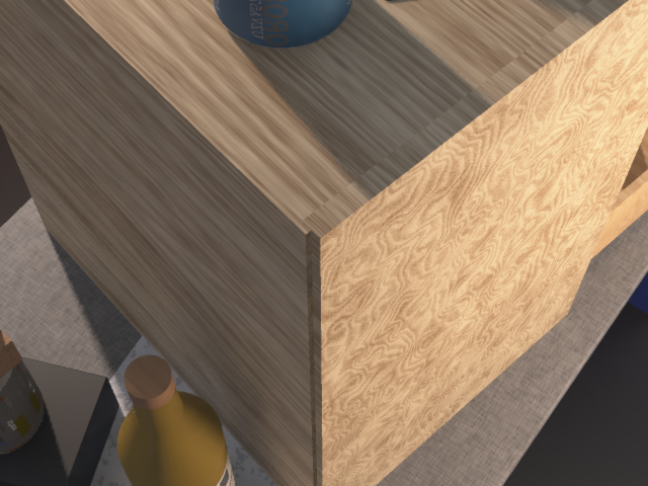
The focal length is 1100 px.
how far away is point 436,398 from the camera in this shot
It's roughly 90.1 centimetres from the lens.

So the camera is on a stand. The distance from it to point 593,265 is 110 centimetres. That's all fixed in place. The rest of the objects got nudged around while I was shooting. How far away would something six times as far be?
Going by the figure you gave, it's 660 centimetres.

